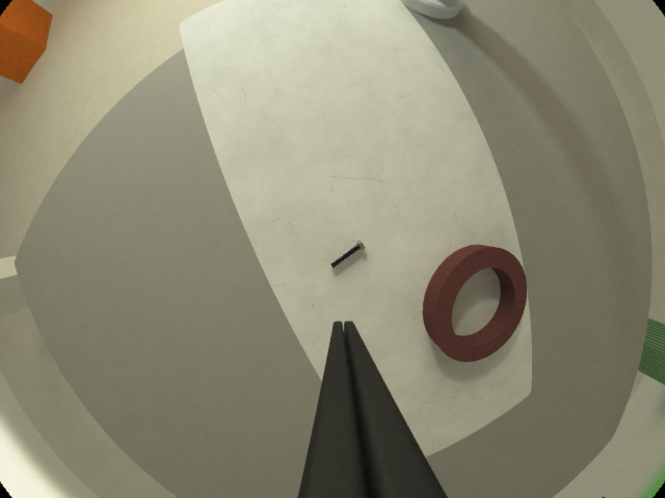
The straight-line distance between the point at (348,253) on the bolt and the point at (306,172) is 7.5 centimetres.
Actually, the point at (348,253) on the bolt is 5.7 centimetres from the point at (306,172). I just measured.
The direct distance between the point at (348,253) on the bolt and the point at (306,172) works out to 5.7 centimetres.
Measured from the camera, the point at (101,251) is 14.9 centimetres away.
